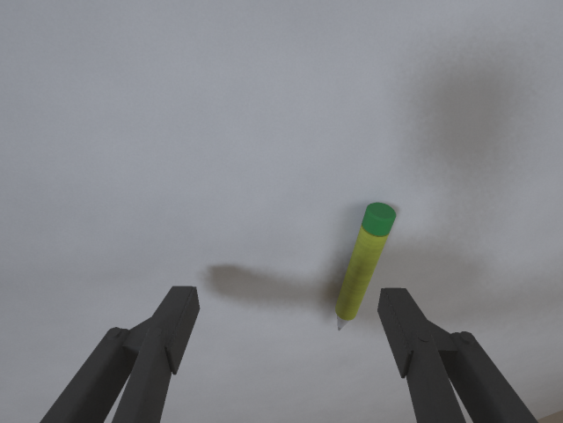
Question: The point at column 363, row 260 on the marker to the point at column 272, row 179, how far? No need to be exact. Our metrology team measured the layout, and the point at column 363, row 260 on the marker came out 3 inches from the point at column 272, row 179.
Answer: 3 inches.

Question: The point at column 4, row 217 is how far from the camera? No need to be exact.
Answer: 5 inches.

